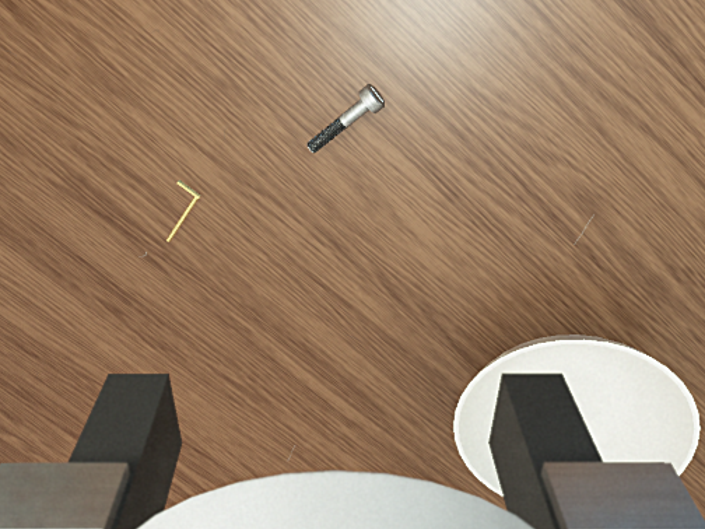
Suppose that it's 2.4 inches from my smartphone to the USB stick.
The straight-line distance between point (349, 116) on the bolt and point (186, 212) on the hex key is 5.1 inches.
